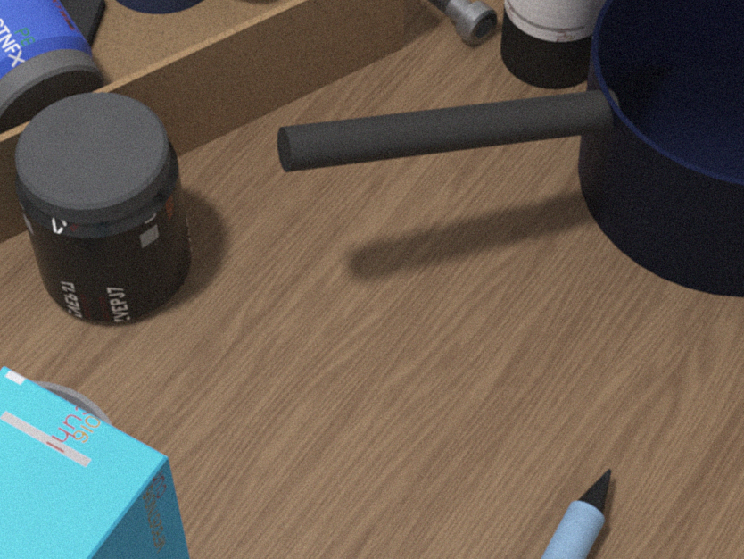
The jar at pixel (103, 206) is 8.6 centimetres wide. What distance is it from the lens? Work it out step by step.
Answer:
True size = 8.6 cm (your figure)
Endpoints: (24, 219), (182, 194)
Size in the image = sqrt((182 - 24)^2 + (219 - 194)^2) = 160 px
Focal length ≈ 1600 px
Depth = focal length * true size / size in the image = 1600 * 8.6 / 160 = 86.0 cm
